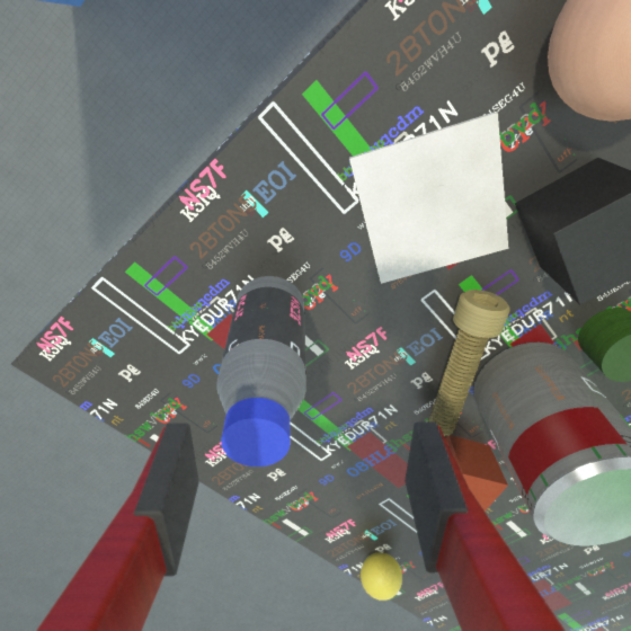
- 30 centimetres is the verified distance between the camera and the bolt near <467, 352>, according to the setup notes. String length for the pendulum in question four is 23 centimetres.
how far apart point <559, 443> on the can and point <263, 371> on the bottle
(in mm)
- Around 171 millimeters.
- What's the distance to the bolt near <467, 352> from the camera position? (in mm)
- 300 millimeters.
